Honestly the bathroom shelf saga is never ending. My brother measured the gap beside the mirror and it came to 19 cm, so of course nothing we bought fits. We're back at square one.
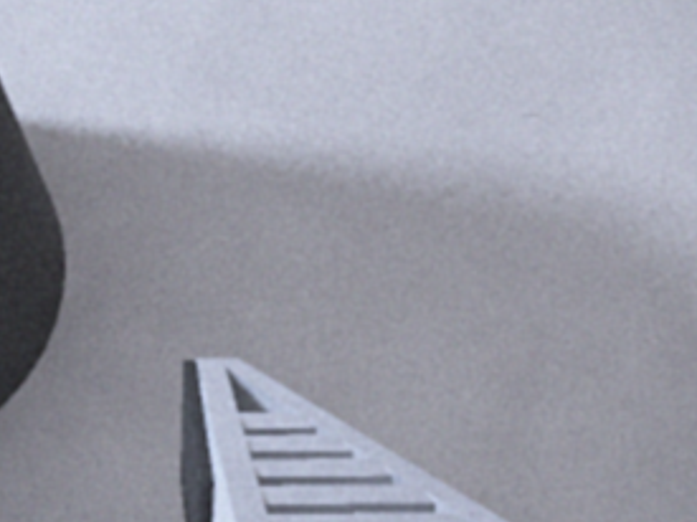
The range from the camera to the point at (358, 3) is 29 cm.
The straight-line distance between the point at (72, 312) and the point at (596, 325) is 9 cm.
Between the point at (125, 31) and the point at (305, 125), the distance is 4 cm.
